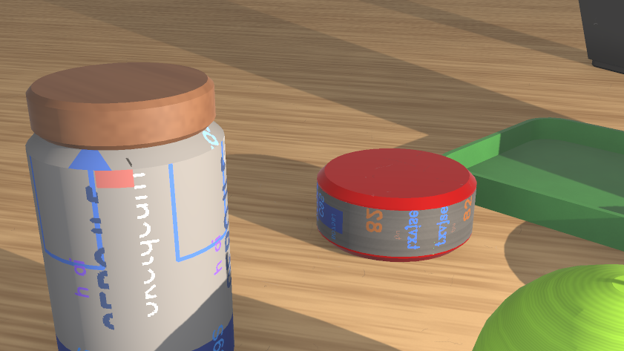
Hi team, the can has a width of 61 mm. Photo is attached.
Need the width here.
61 mm

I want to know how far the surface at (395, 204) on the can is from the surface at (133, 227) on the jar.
approx. 121 mm

